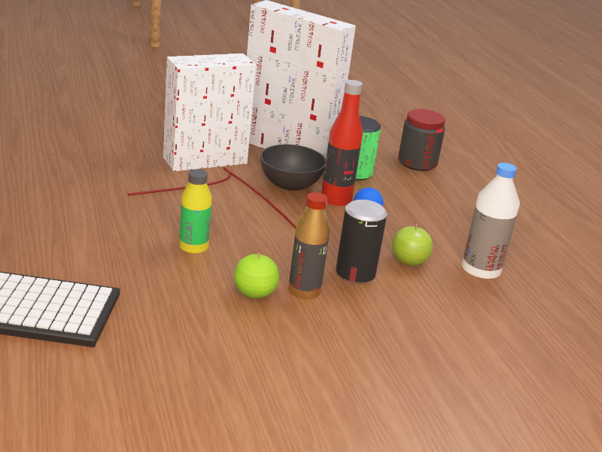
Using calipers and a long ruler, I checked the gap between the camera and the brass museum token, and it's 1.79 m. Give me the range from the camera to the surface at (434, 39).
about 2.62 m

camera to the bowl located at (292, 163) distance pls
about 1.68 m

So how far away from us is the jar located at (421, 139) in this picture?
about 1.73 m

